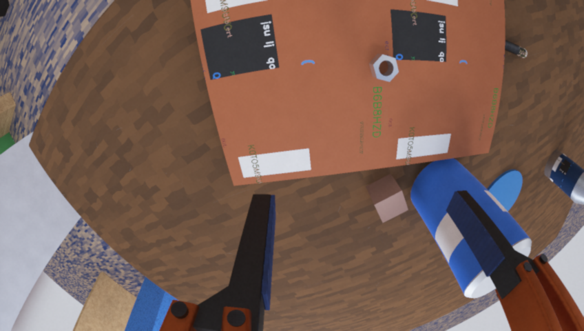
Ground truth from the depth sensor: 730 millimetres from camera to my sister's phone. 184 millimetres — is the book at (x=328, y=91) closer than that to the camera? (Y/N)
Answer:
Y
